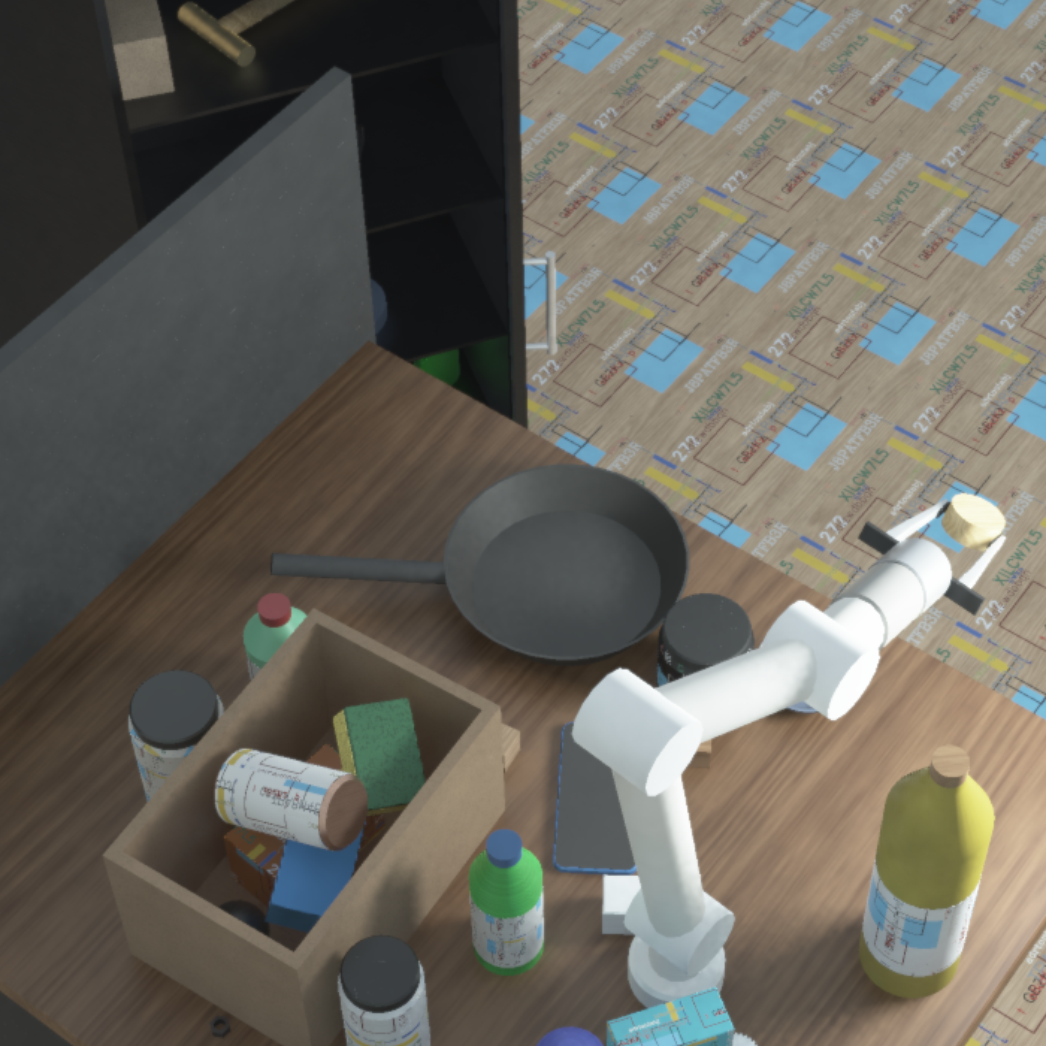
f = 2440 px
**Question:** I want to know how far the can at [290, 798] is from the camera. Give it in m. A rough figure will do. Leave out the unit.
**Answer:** 2

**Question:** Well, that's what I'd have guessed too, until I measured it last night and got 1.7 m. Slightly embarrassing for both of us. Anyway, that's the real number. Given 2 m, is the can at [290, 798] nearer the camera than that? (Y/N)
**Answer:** Y

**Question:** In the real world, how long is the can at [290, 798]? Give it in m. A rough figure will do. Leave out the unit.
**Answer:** 0.1

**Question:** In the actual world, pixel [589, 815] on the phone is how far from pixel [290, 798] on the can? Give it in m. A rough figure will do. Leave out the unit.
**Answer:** 0.3

